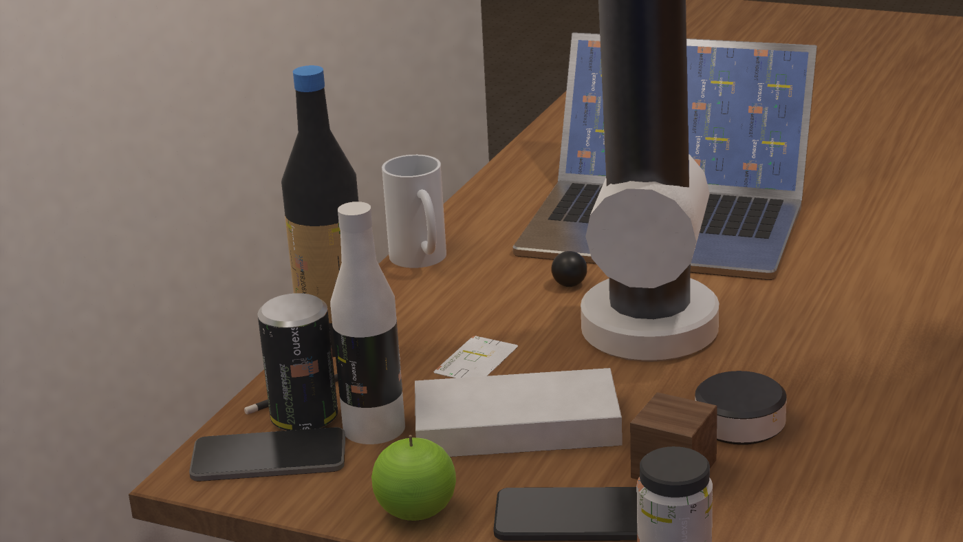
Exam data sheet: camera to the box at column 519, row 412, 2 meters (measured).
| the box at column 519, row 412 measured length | 0.24 meters |
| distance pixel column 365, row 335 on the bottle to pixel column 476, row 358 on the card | 0.28 meters |
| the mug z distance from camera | 2.42 meters |
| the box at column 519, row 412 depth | 2 meters |
